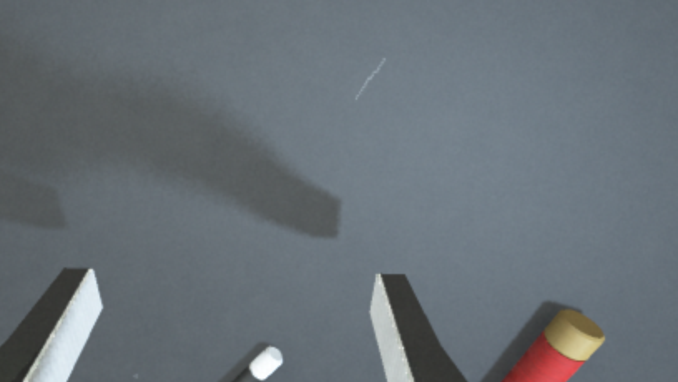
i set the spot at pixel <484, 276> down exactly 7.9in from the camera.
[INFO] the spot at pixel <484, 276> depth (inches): 7.9
